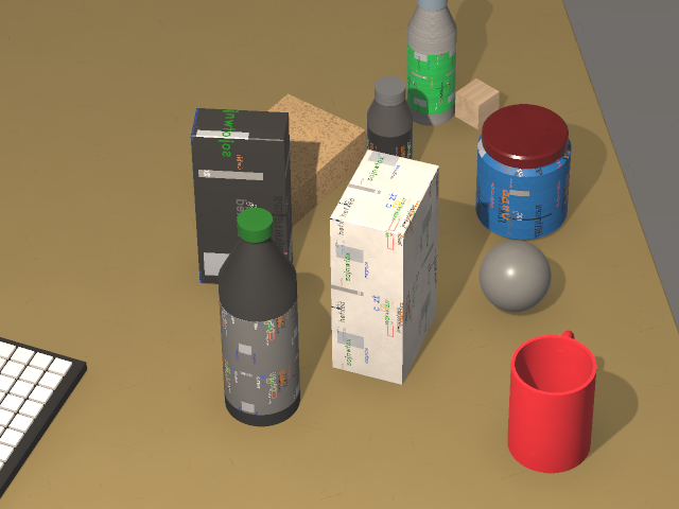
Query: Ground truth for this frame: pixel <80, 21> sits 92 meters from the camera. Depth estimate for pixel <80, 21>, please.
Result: I think there's been a mix-up: it looks like 2.77 meters, not 92 meters.
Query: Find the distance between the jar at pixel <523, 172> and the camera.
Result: 2.45 meters.
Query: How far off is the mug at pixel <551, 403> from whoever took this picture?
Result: 2.23 meters.
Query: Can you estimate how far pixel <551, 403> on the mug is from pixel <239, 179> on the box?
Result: 0.37 meters.
